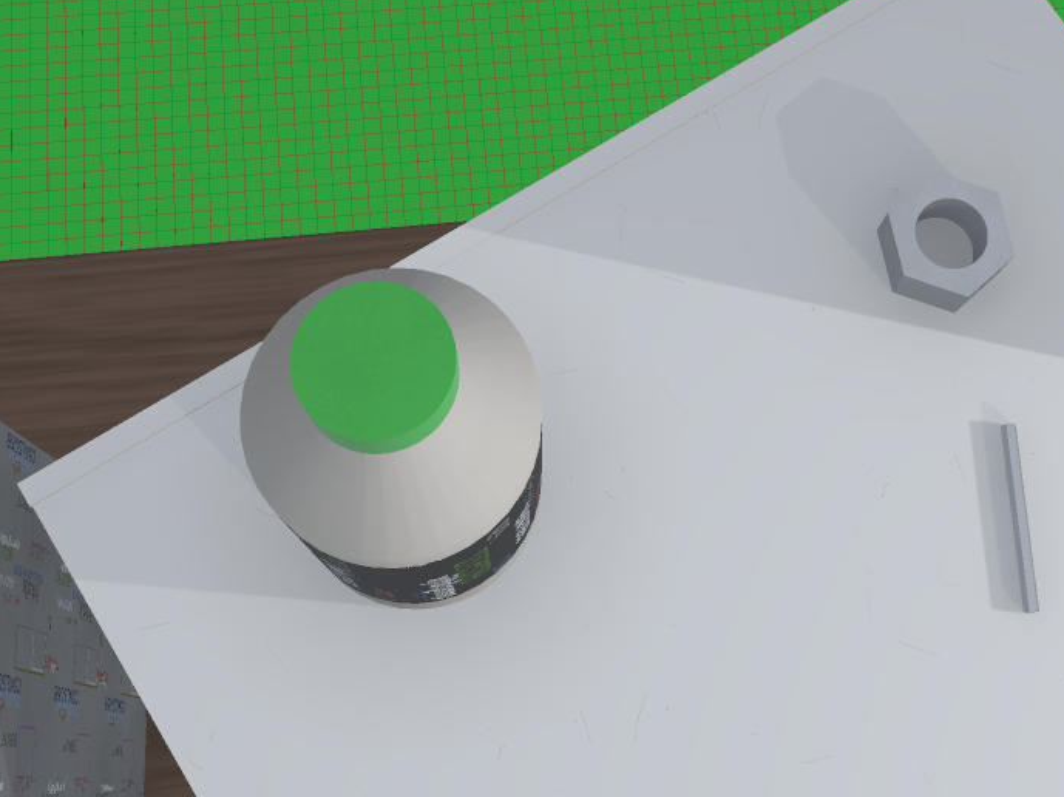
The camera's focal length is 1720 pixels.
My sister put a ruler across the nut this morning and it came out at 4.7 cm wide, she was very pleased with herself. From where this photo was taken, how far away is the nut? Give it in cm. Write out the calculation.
Actual span ≈ 4.7 cm, as given
Opposite edges: (891, 289), (996, 193)
Span in pixels = √((996 − 891)² + (289 − 193)²) = 142 px
Depth = focal length × actual span ÷ span in pixels = 1720 × 4.7 ÷ 142 = 56.9 cm
